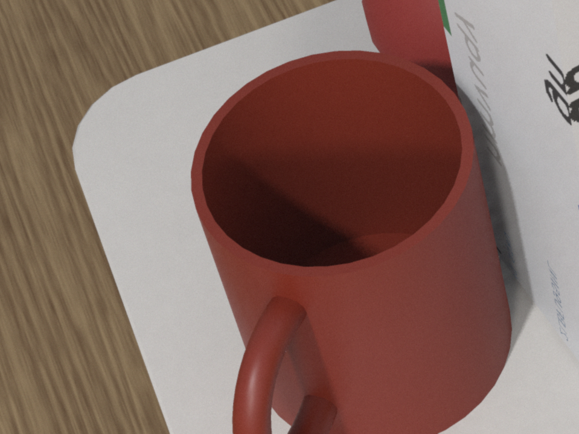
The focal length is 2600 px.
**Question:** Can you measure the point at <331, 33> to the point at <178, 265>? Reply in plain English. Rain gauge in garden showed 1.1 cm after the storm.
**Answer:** Roughly 9.5 cm.

